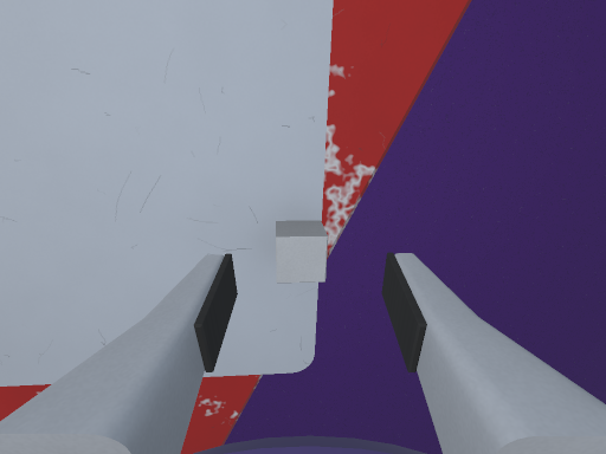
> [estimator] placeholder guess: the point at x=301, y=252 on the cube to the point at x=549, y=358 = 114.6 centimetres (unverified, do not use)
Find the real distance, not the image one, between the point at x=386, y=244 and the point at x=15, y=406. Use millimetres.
~1082 mm
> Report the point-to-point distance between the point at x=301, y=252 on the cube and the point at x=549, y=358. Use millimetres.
~1836 mm
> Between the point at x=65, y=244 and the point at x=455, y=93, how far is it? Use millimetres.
~1119 mm
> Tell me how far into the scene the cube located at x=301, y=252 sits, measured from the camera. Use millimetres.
~117 mm
